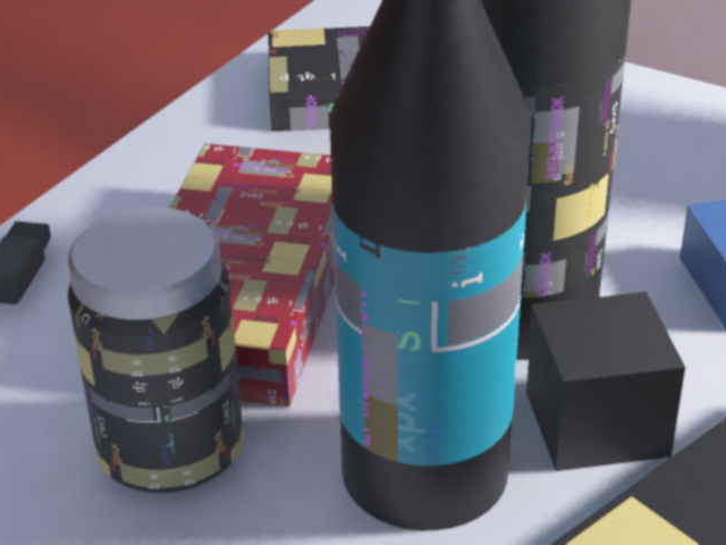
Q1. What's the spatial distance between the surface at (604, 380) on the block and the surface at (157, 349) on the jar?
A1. about 193 millimeters

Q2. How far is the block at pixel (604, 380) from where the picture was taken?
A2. about 612 millimeters

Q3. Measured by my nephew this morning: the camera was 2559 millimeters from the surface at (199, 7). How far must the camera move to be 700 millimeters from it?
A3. 1859 millimeters

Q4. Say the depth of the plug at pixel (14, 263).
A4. about 746 millimeters

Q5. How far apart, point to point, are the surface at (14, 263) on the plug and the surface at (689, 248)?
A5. about 359 millimeters

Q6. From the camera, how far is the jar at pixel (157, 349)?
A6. about 576 millimeters

